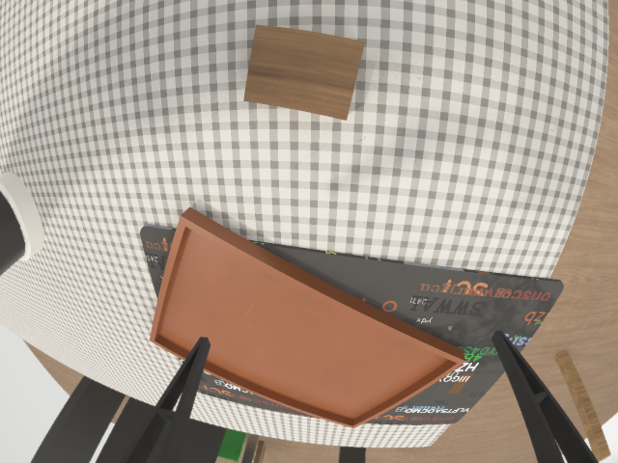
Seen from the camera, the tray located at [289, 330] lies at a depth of 195 millimetres.
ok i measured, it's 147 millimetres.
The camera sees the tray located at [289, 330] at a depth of 147 millimetres.
